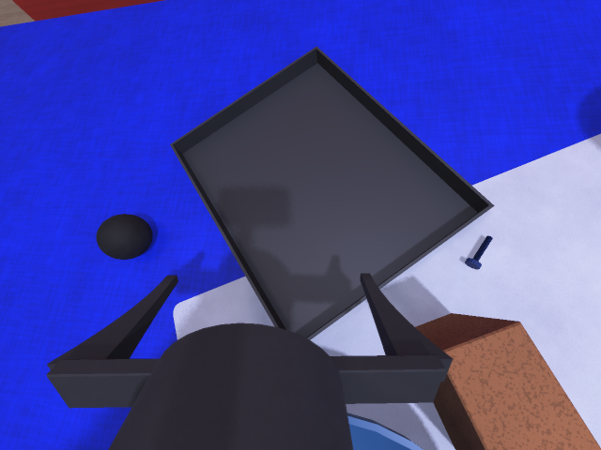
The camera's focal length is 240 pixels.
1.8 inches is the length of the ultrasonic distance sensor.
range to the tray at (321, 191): 8.3 inches
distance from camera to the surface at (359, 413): 6.4 inches
